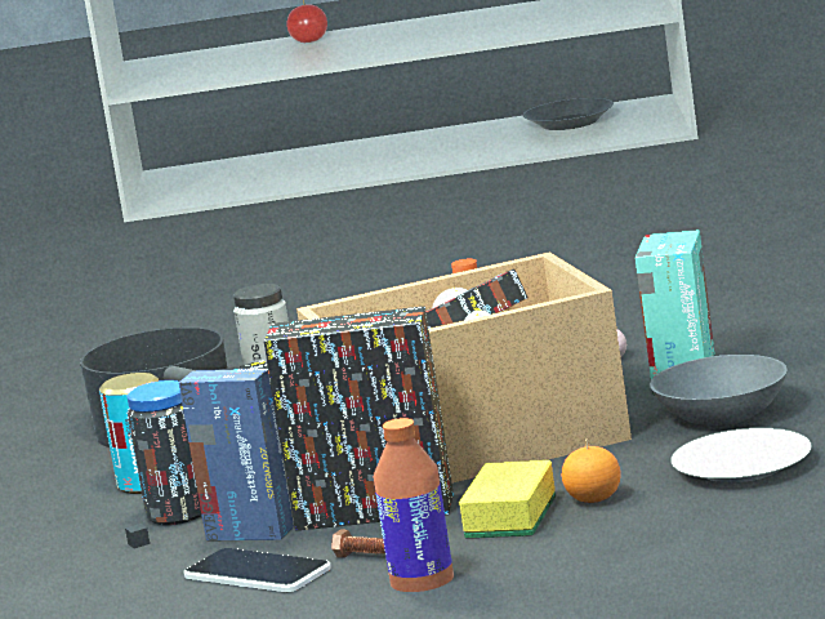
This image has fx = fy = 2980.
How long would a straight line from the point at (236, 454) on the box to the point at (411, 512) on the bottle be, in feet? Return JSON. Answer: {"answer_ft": 0.9}
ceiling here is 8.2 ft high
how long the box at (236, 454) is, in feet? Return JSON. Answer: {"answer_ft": 0.6}
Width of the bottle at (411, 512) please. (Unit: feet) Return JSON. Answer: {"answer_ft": 0.2}
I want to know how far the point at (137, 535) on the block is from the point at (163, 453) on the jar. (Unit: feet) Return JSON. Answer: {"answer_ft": 0.3}
